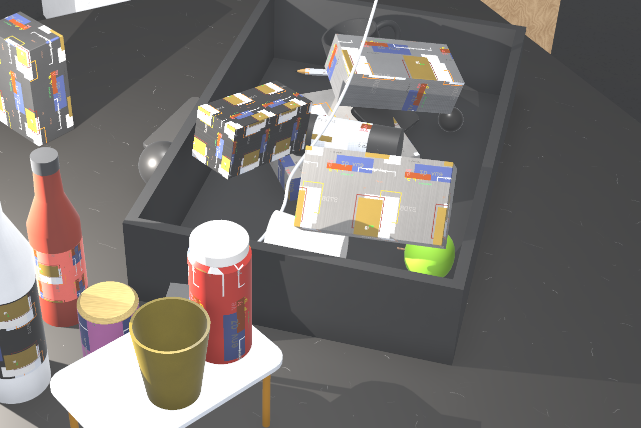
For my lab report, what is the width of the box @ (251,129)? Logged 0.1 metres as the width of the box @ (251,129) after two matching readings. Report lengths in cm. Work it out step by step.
Real span ≈ 10.0 cm (from the question)
No estimate is needed, so the answer is 10.0 cm.
